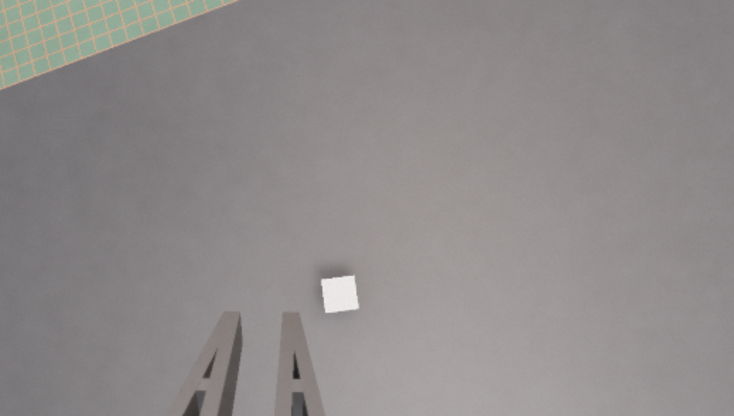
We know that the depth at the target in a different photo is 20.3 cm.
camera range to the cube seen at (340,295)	38.2 cm
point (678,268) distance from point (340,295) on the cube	27.3 cm
